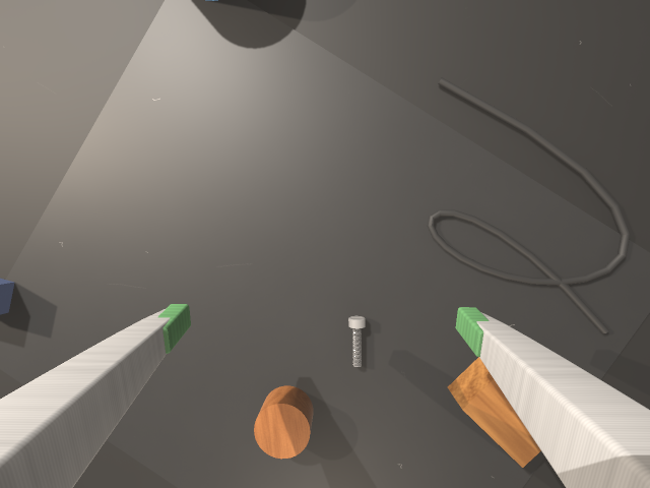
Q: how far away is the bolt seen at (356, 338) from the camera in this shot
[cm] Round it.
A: I'd say 19 cm.
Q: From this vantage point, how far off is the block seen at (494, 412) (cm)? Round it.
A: The camera is 17 cm from the block seen at (494, 412).
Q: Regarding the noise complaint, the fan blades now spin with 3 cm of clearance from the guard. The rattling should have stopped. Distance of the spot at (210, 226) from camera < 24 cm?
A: yep
